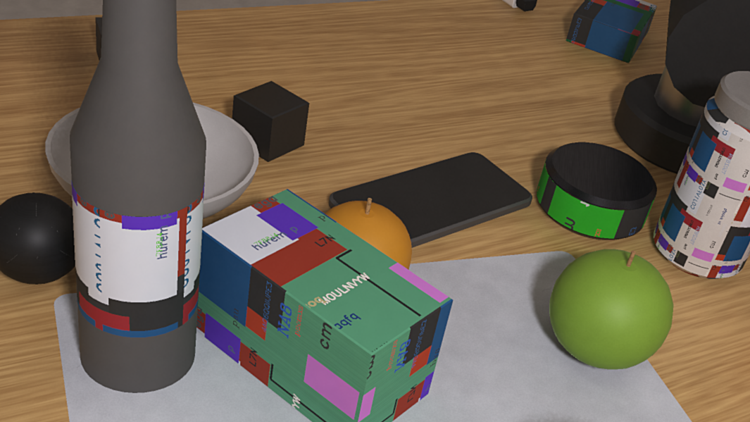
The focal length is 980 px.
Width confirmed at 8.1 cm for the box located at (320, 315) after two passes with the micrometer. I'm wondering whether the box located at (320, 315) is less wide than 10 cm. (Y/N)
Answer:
Y.
